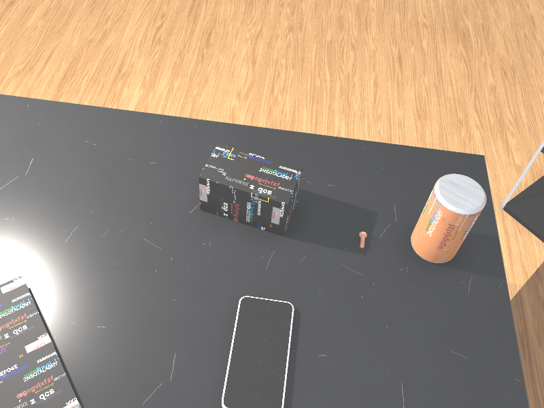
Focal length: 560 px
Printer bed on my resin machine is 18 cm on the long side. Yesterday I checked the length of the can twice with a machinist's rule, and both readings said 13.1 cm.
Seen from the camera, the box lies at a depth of 75.4 cm.
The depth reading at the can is 71.3 cm.
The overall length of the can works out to 13.1 cm.
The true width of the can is 6.4 cm.
